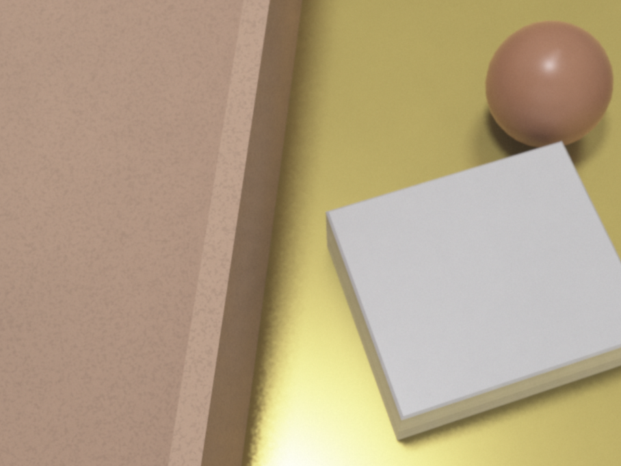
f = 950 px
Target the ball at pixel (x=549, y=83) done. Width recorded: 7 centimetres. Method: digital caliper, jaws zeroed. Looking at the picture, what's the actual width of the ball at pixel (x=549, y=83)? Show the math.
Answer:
Actual span ≈ 7.0 cm (given)
No estimate is needed, so the answer is 7.0 cm.
